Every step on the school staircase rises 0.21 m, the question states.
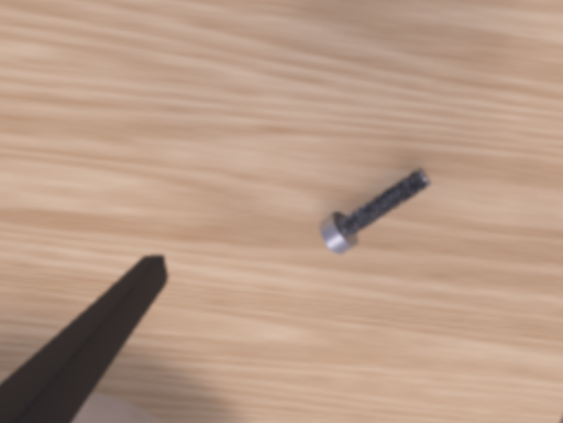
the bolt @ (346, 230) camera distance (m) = 0.16
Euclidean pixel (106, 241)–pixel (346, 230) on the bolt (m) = 0.1
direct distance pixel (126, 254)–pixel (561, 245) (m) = 0.18
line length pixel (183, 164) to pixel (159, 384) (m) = 0.12
